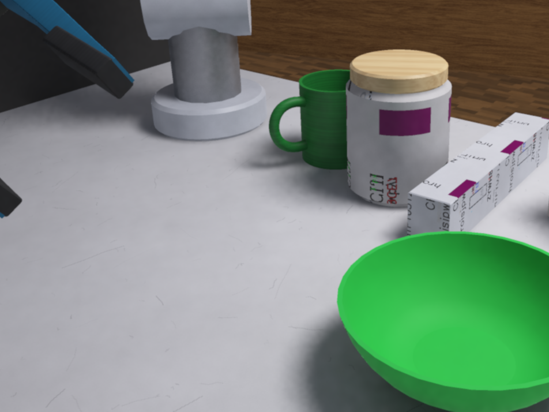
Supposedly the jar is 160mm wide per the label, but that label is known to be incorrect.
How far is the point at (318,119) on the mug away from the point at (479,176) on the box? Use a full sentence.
The Euclidean distance from the point at (318,119) on the mug to the point at (479,176) on the box measures 172mm.

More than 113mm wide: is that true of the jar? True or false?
False

